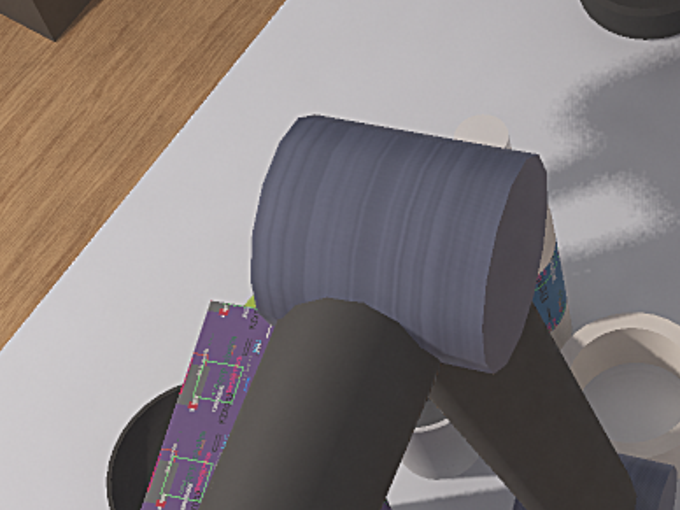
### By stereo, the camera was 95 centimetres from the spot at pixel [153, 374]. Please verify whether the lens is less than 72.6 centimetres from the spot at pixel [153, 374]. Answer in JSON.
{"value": false}

